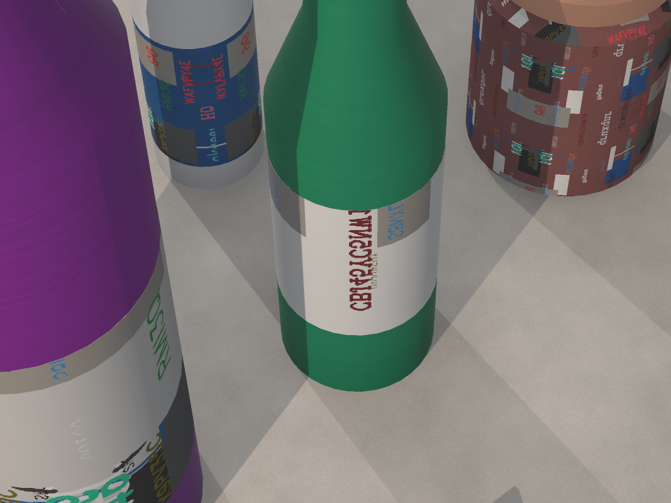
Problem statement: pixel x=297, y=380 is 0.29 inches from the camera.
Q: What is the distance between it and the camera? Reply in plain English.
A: That 0.29 inches doesn't fit this picture. I'd estimate 24.9 inches.
